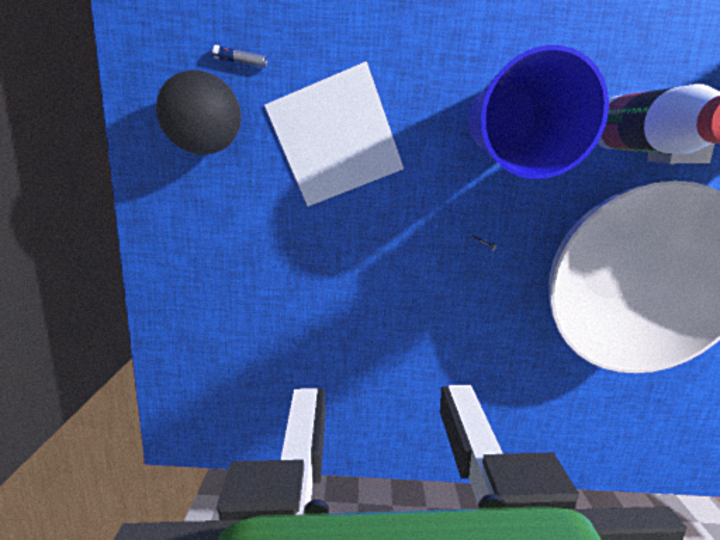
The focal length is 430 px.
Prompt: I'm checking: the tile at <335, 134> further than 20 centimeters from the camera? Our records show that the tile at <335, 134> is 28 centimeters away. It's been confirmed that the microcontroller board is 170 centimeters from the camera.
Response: Yes

